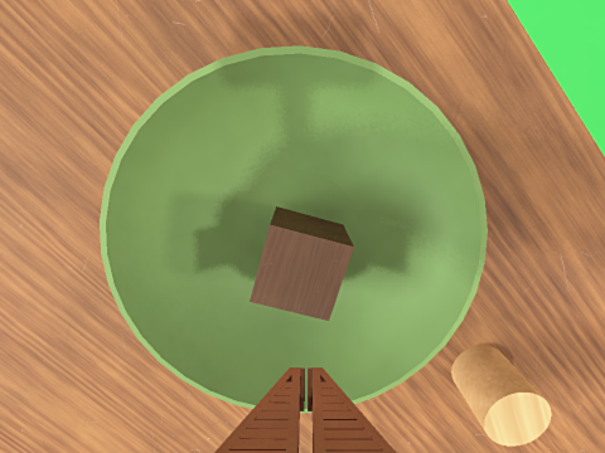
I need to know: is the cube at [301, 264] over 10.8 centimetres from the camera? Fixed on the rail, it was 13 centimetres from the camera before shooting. Yep
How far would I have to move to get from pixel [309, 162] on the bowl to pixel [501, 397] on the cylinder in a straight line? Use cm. 14.1 centimetres
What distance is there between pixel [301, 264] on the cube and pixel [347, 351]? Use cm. 6 centimetres
